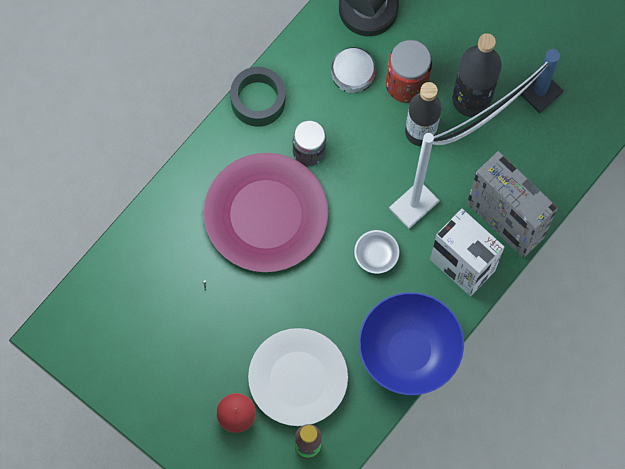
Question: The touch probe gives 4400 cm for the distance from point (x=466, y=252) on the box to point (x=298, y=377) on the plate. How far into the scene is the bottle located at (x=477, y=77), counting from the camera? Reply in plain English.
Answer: It's roughly 372 cm from the lens.

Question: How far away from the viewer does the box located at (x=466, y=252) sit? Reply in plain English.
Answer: Approximately 365 cm.

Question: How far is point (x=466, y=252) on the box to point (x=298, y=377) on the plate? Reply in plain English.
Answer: About 40 cm, going by the photo. Is 4400 cm a typo?

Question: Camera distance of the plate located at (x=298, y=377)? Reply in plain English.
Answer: Estimated at 376 cm.

